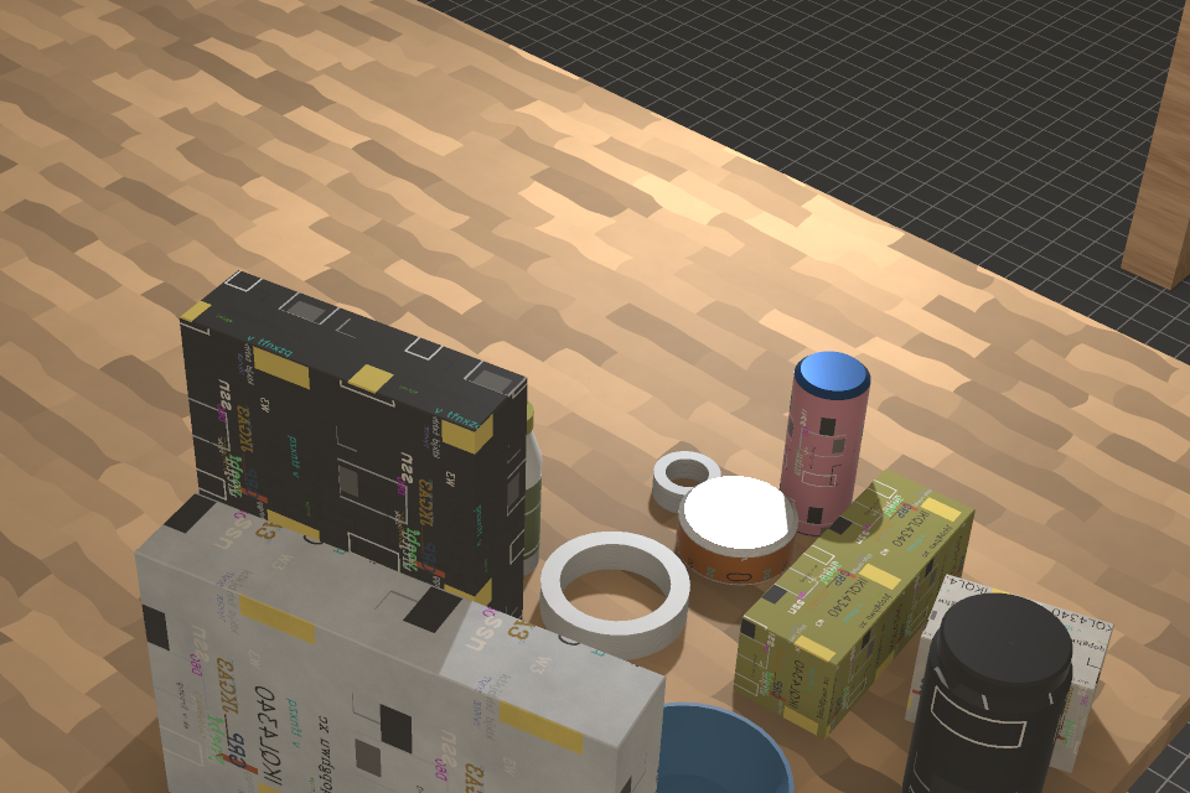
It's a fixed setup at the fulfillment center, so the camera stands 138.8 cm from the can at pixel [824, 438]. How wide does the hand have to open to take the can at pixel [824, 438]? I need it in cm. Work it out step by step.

Distance from the camera ≈ 138.8 cm (from the question)
Opposite edges: (786, 438), (860, 449)
Apparent size = √((860 − 786)² + (449 − 438)²) = 75 px
Focal length ≈ 1990 px
True size = distance from the camera × apparent size ÷ focal length = 138.8 × 75 ÷ 1990 = 5.2 cm
